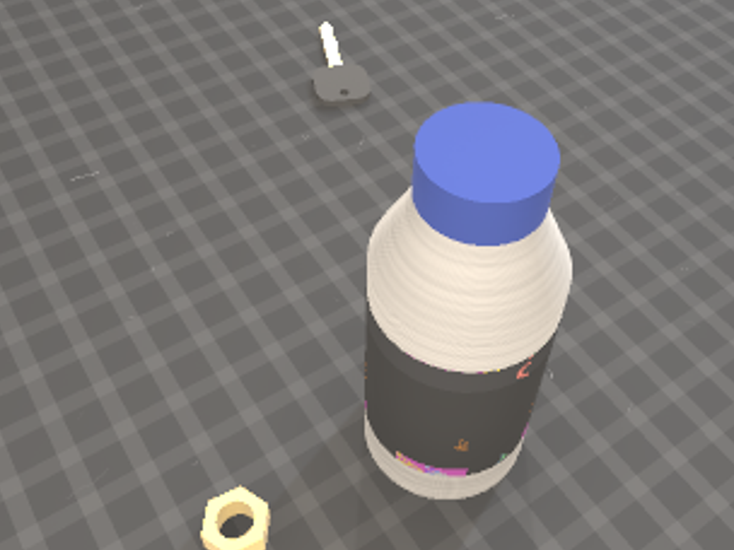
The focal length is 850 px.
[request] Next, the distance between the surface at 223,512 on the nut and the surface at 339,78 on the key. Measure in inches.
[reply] About 7.5 in
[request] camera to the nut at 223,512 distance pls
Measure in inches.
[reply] About 9.5 in
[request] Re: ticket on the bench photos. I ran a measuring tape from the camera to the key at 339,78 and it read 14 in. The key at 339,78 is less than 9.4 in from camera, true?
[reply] No
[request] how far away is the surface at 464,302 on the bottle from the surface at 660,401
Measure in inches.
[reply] About 4.6 in
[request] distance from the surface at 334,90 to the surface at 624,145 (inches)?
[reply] About 4.8 in
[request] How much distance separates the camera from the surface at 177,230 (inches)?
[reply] About 12.1 in
